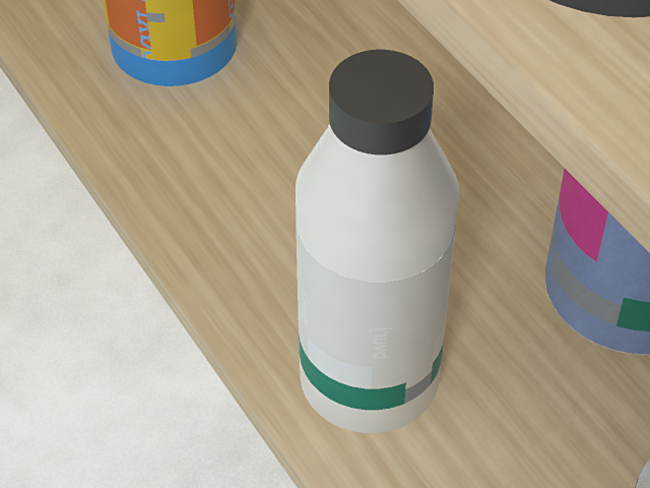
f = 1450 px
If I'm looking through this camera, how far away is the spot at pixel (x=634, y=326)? Around 51.5 cm.
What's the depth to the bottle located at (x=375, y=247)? Around 43.3 cm.
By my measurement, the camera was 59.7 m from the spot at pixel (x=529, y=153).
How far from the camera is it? Roughly 59.7 cm. The 59.7 m figure must have the wrong number or unit.
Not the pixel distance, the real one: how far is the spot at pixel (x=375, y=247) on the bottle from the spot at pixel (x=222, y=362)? Around 11.9 cm.
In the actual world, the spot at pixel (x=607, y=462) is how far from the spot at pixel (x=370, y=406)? Around 8.5 cm.
